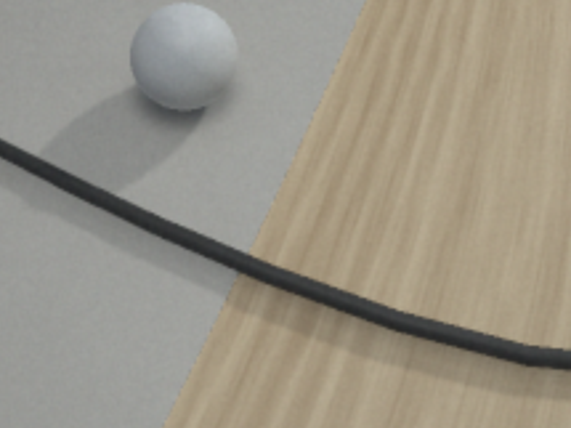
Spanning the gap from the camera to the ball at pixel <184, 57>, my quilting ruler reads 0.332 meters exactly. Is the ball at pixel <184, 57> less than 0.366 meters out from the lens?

Yes

